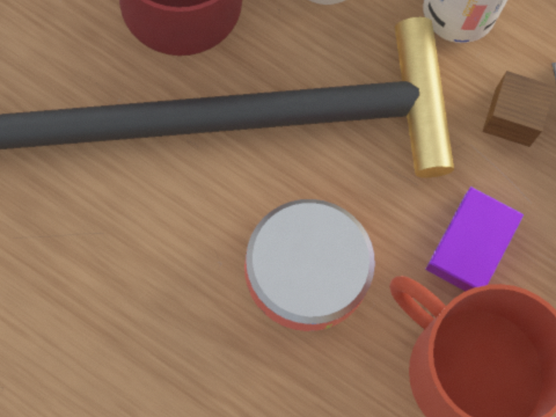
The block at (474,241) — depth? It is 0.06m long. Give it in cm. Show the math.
Physical size = 6.0 cm, as given
Endpoints: (453, 283), (496, 201)
Apparent size = √((496 - 453)² + (283 - 201)²) = 93 px
Focal length ≈ 1320 px
Depth = focal length · physical size / apparent size = 1320 · 6.0 / 93 = 85.2 cm
